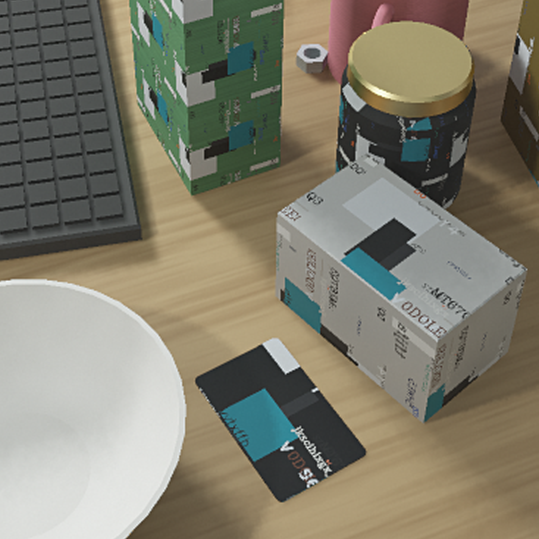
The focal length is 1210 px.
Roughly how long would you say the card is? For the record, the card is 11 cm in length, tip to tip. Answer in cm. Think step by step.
Real span ≈ 11.0 cm (given)
Answer: 11.0 cm
